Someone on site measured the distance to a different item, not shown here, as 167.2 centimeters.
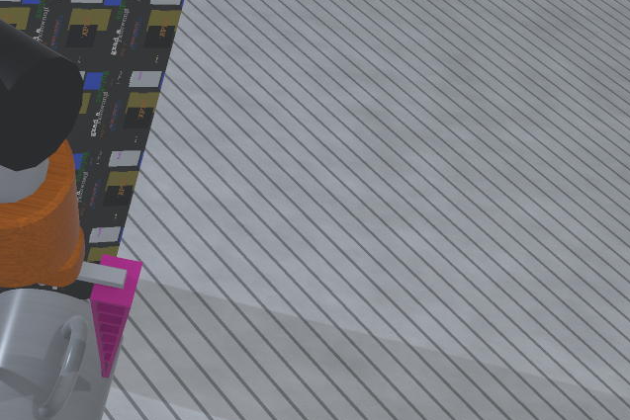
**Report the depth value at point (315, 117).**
Around 202 centimeters.

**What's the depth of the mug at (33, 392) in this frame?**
Around 114.9 centimeters.

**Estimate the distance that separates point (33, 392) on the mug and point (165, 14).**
Around 39.6 centimeters.

